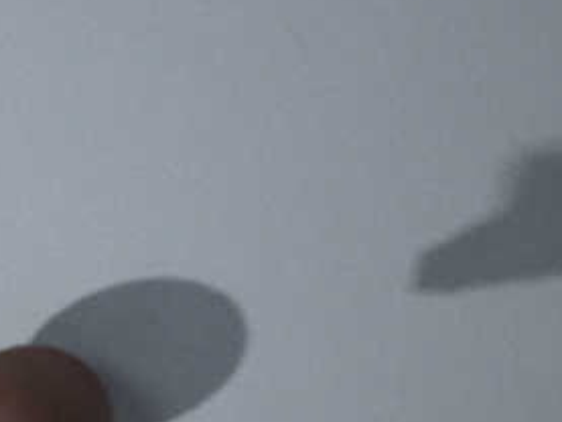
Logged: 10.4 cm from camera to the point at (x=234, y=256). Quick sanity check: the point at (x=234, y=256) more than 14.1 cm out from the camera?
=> no
